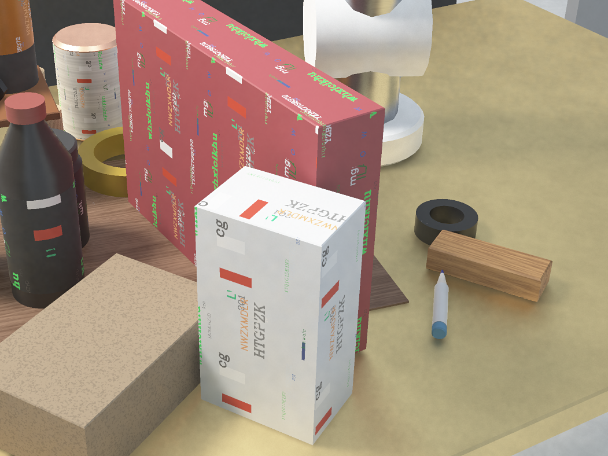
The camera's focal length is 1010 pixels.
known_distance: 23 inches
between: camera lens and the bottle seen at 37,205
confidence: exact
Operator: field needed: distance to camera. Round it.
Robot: 23 inches
